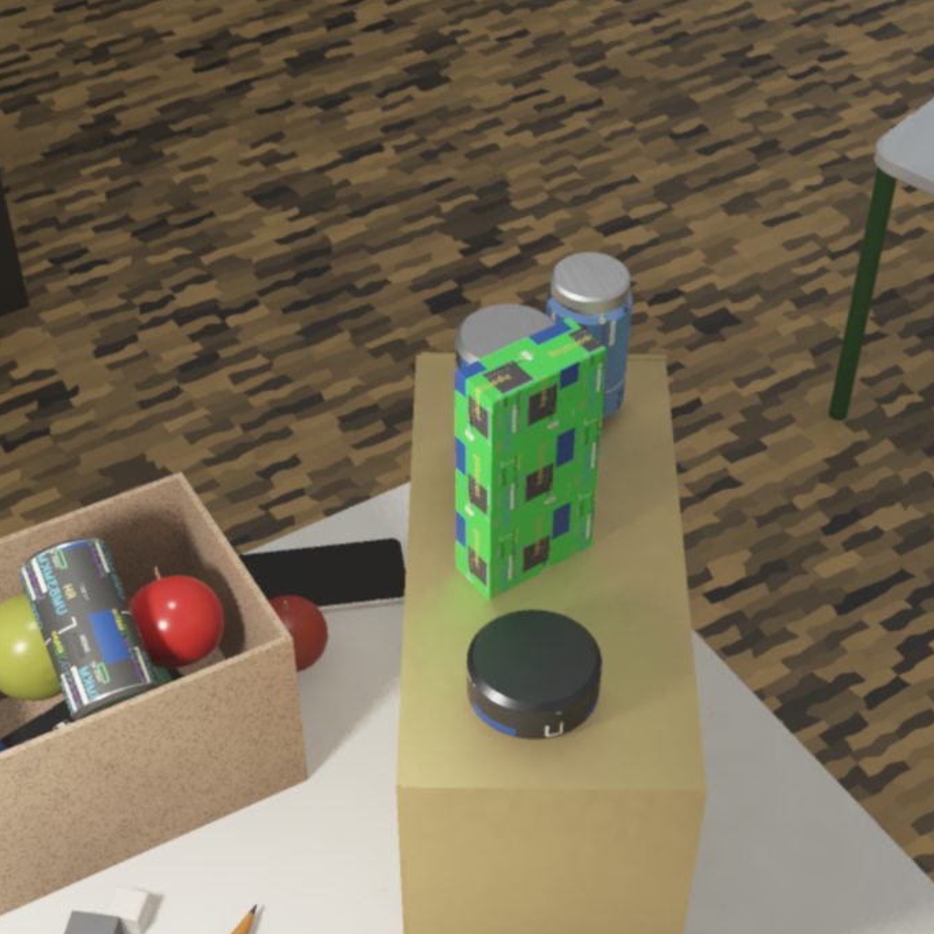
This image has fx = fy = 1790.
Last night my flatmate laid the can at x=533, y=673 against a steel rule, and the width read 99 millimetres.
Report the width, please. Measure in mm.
99 millimetres
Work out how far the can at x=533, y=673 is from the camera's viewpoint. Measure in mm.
1339 millimetres
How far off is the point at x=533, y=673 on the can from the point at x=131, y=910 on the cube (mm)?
471 millimetres
